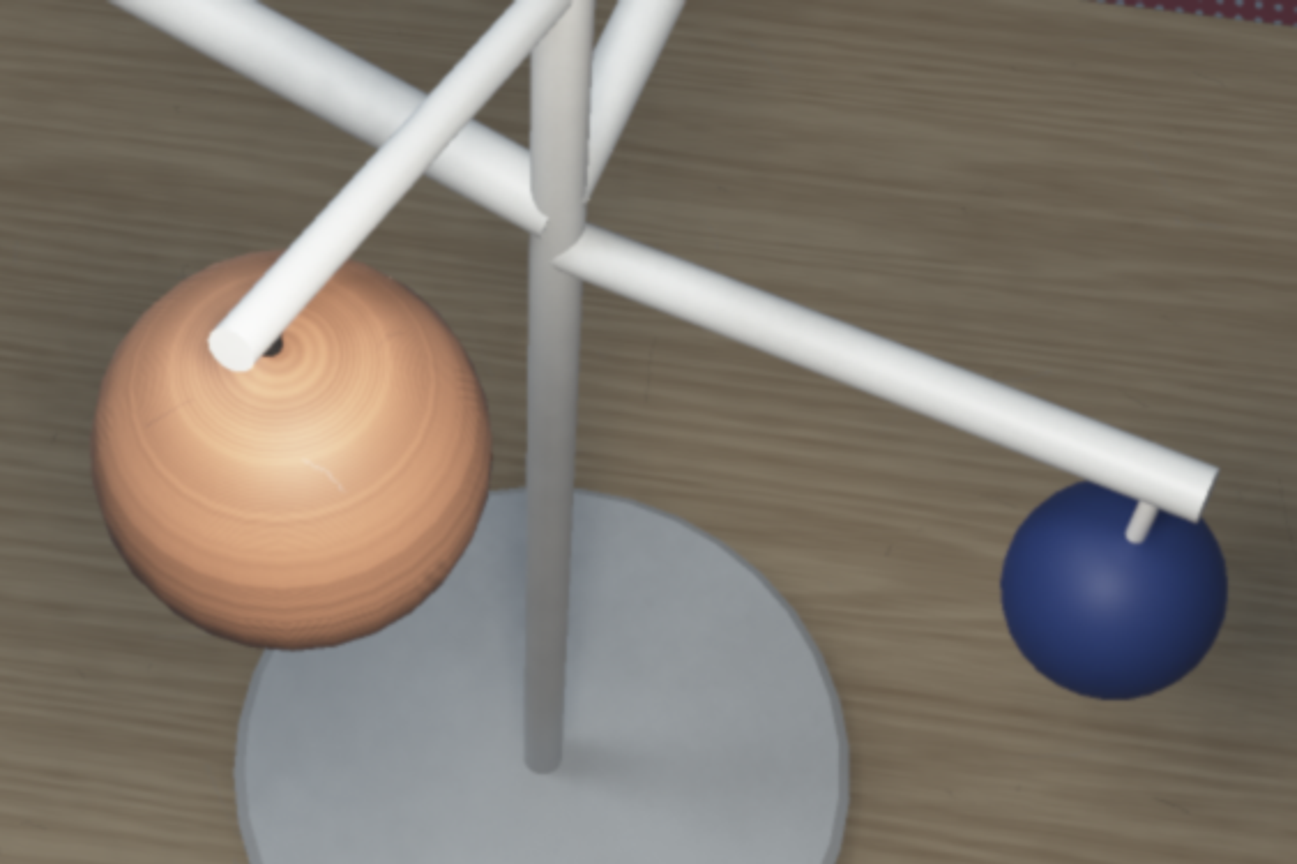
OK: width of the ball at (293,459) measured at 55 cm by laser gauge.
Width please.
It looks closer to 55 mm, so I'd double-check that 55 cm.
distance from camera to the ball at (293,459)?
Around 371 mm.
